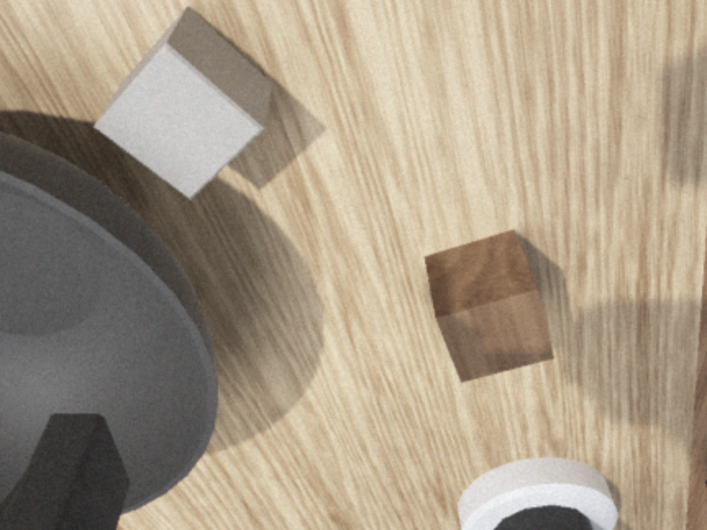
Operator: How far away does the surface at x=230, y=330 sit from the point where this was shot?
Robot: About 0.298 meters from the camera.
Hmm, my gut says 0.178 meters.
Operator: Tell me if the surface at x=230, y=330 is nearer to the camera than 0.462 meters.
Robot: Yes.
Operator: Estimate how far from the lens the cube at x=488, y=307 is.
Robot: Looks like 0.241 meters.
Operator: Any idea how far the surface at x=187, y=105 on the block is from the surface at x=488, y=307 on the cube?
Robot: My estimate is 0.127 meters.
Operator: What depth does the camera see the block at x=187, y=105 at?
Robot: I'd estimate 0.192 meters.
